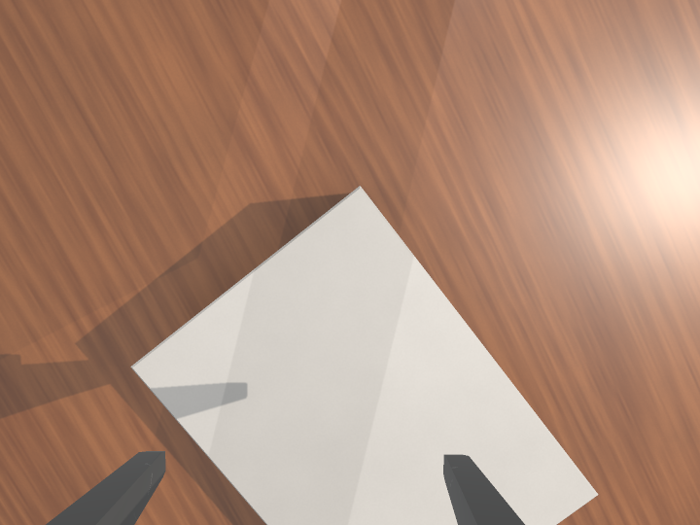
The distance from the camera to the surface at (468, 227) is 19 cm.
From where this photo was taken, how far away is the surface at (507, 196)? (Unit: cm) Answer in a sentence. It's 18.9 cm away.
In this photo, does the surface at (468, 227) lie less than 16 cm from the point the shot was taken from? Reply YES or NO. NO
